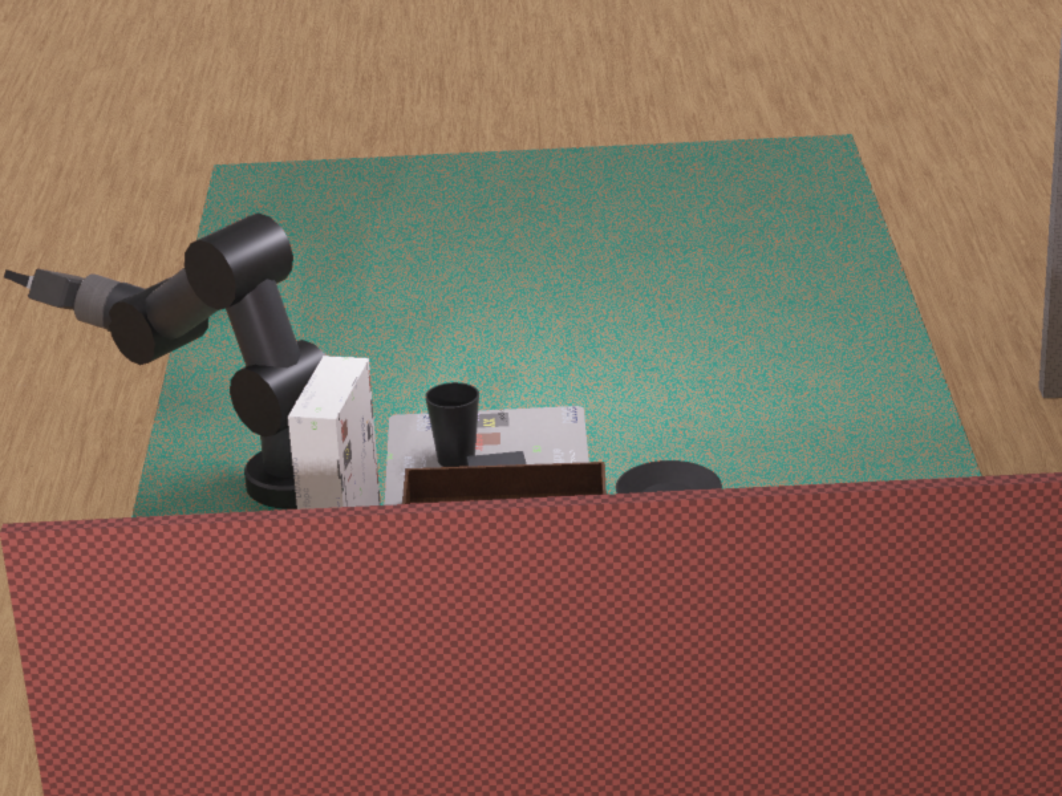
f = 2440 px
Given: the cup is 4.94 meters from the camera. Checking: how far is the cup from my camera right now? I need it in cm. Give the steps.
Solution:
Depth ≈ 494.0 cm (from the question)
No estimate is needed, so the answer is 494.0 cm.
